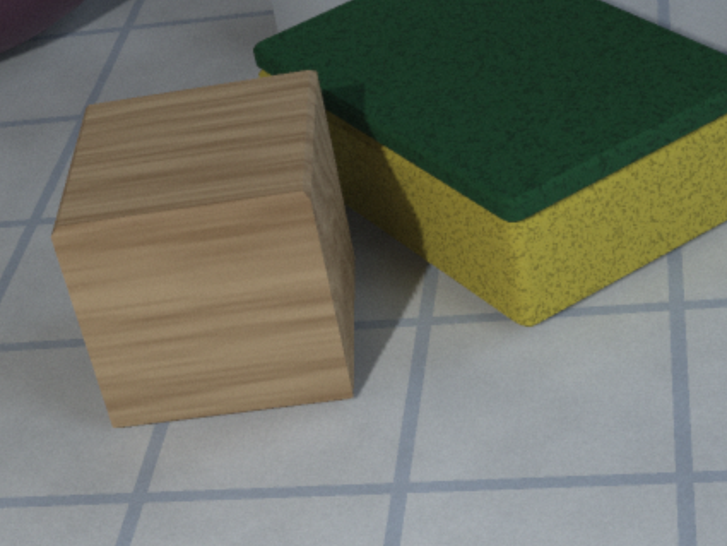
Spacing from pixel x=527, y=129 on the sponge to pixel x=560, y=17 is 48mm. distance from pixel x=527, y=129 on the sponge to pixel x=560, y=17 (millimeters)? 48mm.
